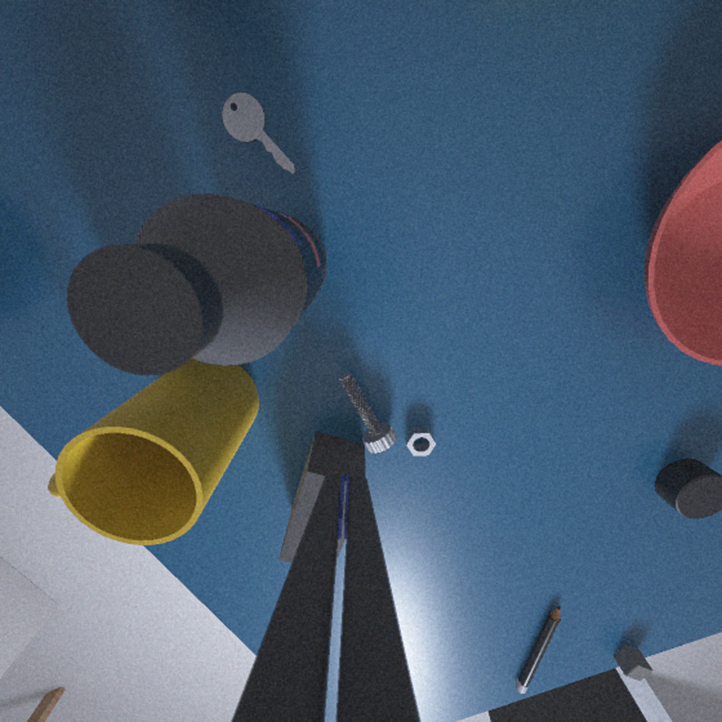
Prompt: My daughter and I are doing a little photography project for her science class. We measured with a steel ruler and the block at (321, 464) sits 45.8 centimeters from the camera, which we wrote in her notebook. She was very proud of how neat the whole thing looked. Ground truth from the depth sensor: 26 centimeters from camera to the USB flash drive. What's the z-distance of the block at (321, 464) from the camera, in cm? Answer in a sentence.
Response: The scene depth at the block at (321, 464) is 45.8 centimeters.

